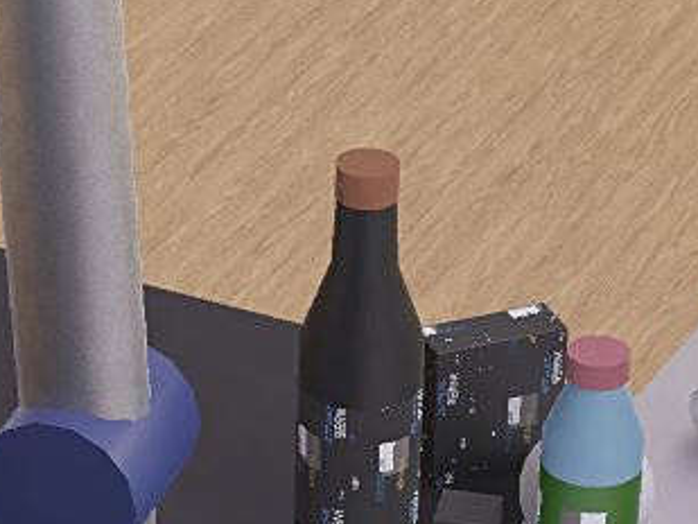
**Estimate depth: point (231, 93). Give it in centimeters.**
453

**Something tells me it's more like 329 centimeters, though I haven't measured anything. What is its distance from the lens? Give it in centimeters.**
453

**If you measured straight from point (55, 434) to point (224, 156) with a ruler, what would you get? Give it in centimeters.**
258

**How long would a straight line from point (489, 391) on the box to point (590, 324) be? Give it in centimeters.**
204

